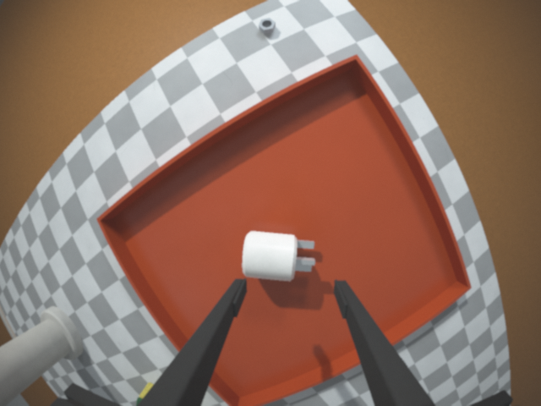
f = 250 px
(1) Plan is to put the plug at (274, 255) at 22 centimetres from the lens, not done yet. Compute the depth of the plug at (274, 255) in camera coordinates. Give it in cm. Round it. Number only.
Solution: 20
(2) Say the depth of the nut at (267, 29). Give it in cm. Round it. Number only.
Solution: 22
